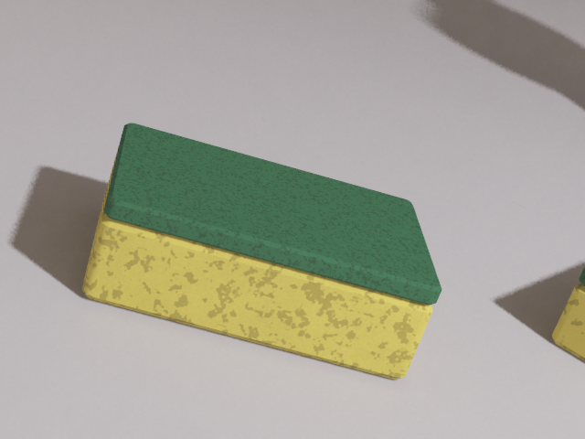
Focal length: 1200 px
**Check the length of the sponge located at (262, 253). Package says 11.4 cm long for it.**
11.4 cm

